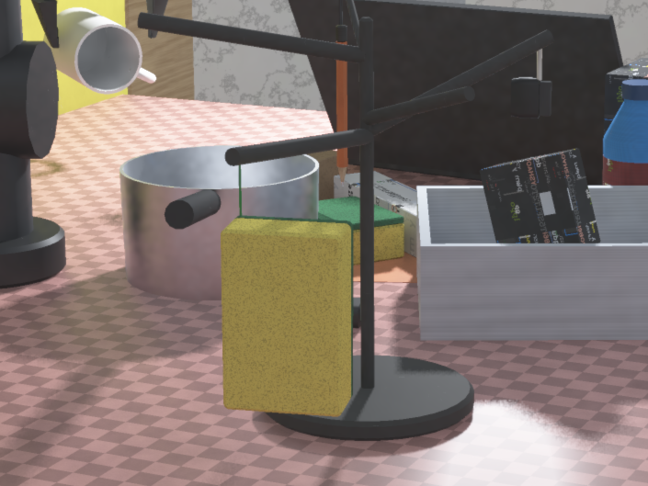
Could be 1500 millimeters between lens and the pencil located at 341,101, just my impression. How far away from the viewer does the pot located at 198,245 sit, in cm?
168
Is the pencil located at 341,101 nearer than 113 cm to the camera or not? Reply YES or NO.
NO
